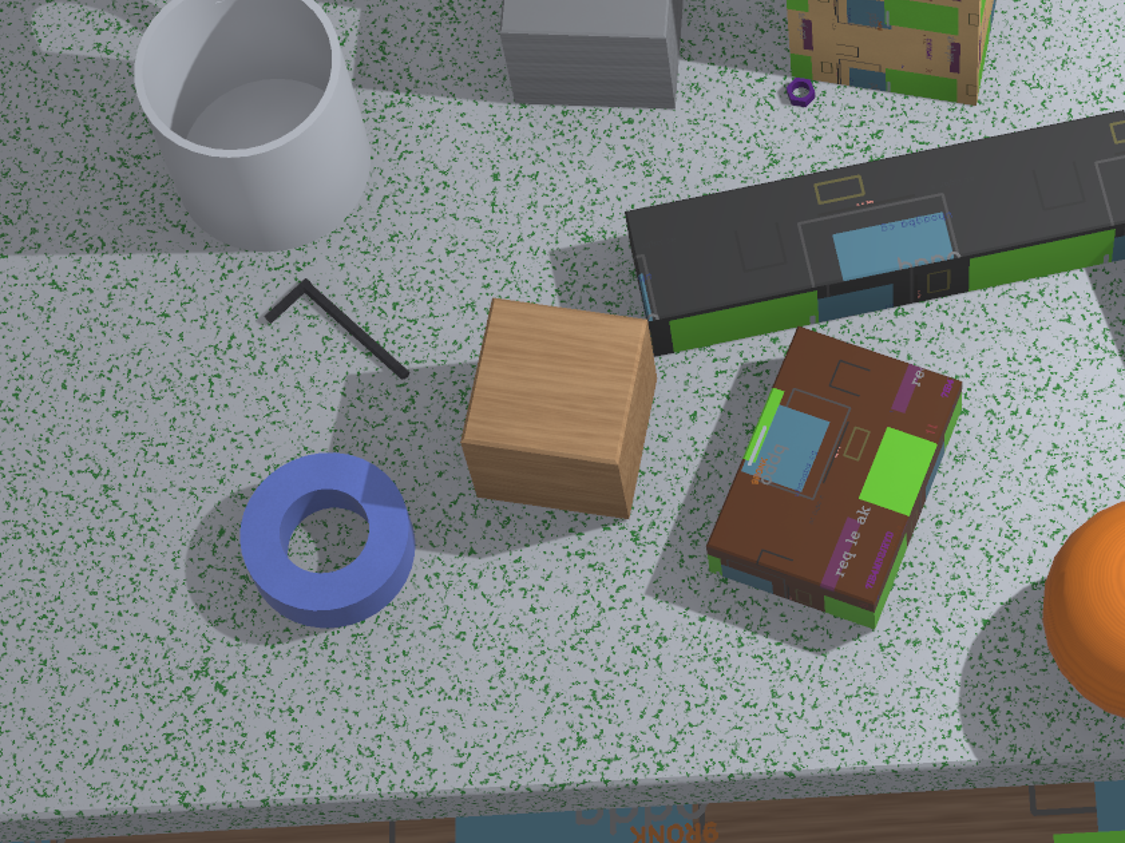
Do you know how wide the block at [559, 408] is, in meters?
It's about 0.06 m across.

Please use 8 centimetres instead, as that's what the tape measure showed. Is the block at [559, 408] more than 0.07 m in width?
Yes.

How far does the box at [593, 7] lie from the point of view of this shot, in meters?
That's 1.68 m.

